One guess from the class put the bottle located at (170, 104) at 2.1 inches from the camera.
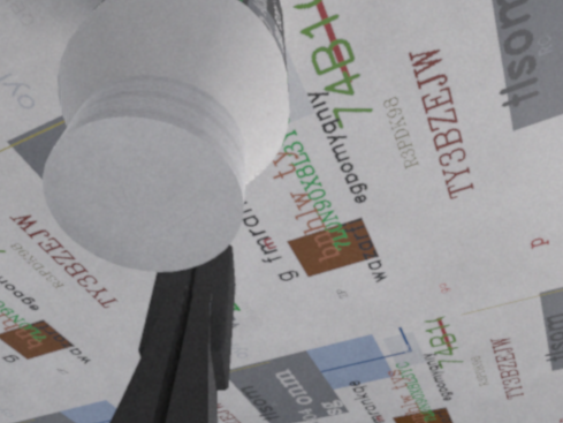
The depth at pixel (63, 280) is 8.7 inches.
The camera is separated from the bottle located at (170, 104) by 2.5 inches.
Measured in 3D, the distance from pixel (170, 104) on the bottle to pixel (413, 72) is 4.5 inches.
